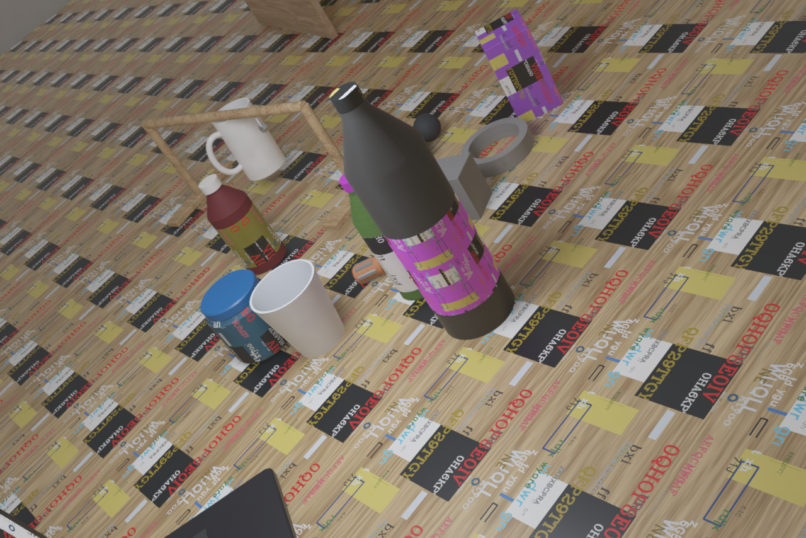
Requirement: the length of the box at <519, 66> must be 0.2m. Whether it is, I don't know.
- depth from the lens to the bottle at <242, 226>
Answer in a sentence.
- It's about 1.33m away.
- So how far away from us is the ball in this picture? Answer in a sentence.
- It's about 1.4m away.
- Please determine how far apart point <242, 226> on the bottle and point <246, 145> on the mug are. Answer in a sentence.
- It comes to 0.21m.
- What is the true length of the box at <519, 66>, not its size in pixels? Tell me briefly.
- Around 0.15m, longest side.
